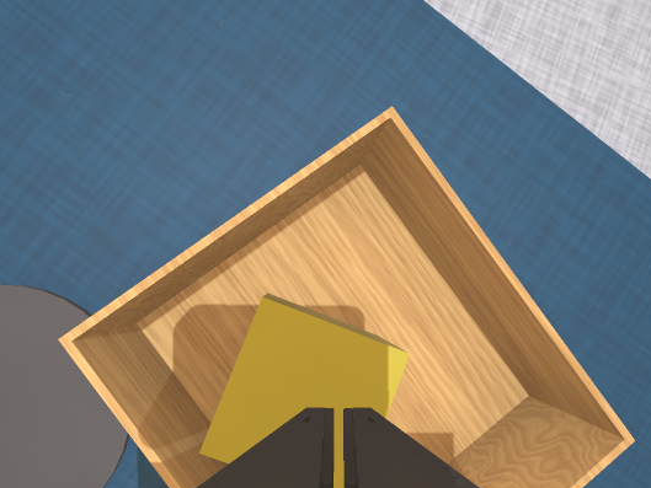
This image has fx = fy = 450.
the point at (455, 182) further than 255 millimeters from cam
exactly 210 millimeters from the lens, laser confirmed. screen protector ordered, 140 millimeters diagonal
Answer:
no
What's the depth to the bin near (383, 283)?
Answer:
about 200 millimeters
